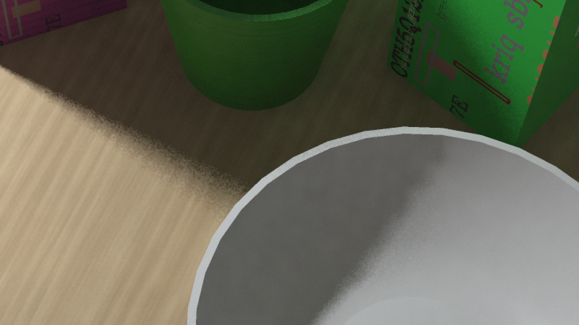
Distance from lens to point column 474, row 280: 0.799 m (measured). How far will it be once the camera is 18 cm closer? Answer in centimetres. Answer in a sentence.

That comes to 61.9 cm.

